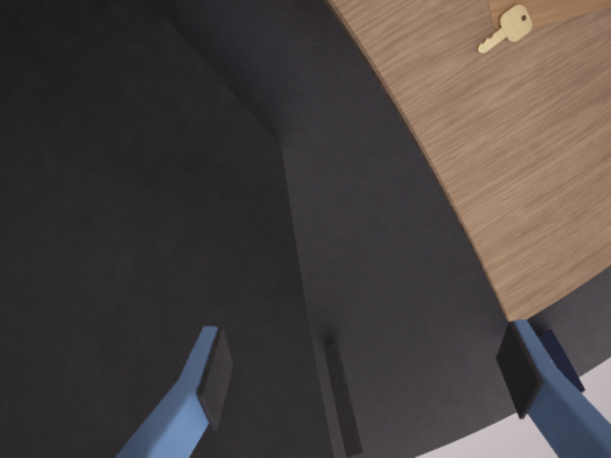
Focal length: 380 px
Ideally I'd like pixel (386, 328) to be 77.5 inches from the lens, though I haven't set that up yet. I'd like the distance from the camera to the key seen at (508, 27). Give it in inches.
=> 7 inches
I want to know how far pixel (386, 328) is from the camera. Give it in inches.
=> 71.2 inches
